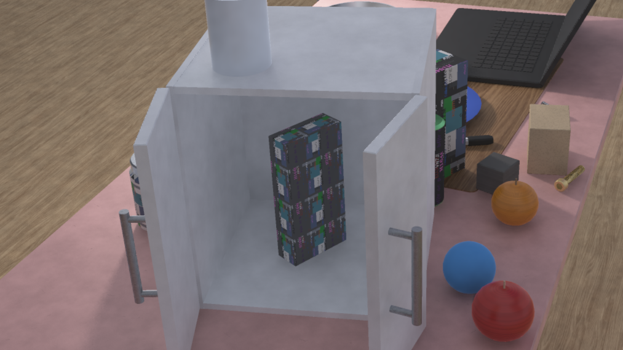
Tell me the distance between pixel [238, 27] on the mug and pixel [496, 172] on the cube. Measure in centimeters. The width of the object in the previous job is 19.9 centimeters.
51.7 centimeters

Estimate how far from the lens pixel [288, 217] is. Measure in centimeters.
125.4 centimeters

